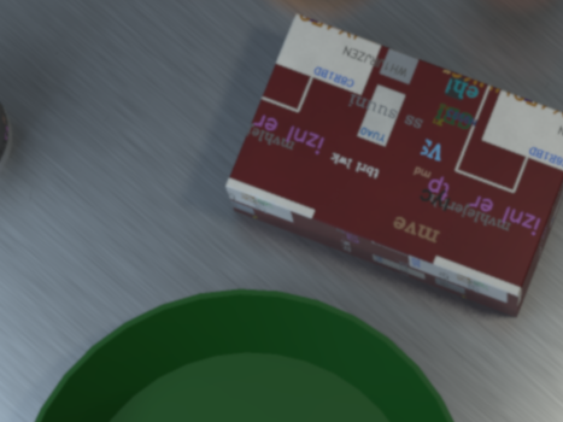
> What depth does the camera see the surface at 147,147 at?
1.8m
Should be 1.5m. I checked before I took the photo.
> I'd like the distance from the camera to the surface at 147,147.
1.5m
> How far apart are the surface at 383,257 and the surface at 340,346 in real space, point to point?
0.04m
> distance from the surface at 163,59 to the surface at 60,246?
0.1m
